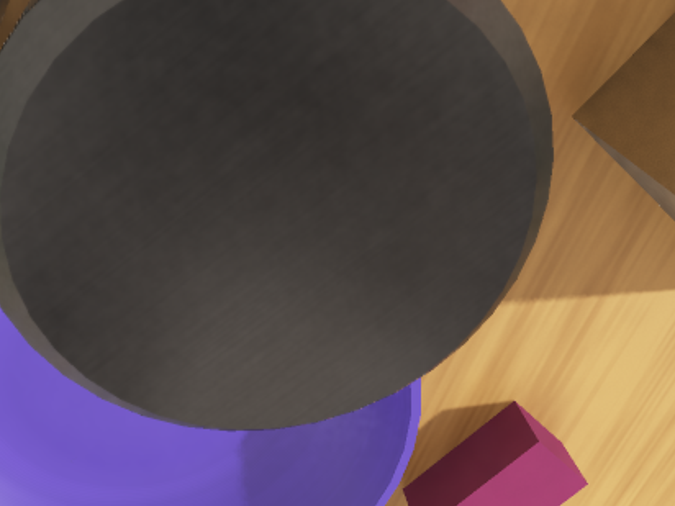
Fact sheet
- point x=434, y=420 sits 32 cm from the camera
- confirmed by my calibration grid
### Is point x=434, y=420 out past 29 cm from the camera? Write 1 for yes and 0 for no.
1

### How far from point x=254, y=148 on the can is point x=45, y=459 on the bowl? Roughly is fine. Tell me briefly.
23 cm

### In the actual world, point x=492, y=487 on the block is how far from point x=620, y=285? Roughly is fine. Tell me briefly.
9 cm

